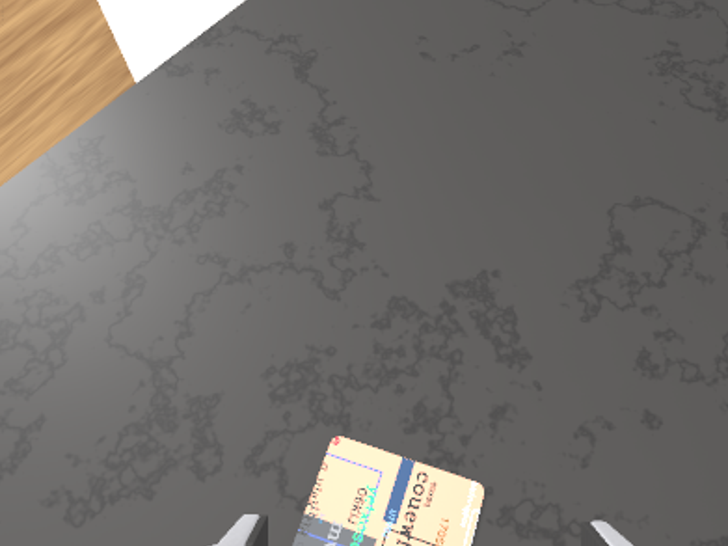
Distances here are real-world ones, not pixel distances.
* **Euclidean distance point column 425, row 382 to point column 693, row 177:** 14.6 cm
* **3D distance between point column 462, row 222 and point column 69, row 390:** 15.9 cm
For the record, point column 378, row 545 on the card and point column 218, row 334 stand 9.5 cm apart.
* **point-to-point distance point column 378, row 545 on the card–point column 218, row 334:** 9.5 cm
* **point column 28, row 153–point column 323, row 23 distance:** 47 cm
